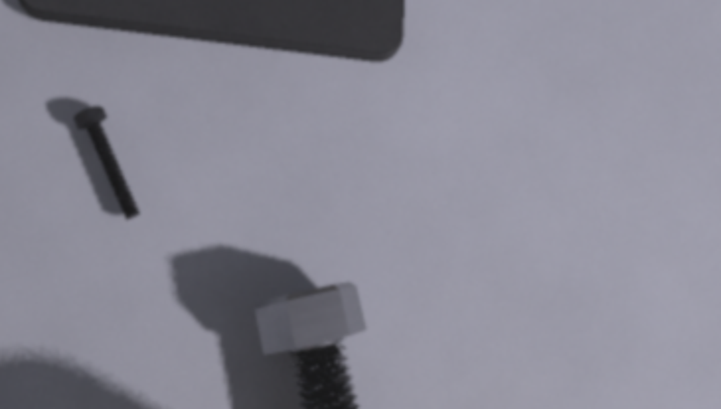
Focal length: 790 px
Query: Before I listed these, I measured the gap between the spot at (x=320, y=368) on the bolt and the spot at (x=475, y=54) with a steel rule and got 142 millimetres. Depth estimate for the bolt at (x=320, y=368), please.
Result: It's 269 millimetres away.
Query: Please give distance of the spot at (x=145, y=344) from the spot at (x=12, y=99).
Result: It comes to 102 millimetres.
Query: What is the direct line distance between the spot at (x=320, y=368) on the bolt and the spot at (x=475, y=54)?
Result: I get 142 millimetres.
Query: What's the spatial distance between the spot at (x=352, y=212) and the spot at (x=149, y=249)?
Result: Straight line: 76 millimetres.
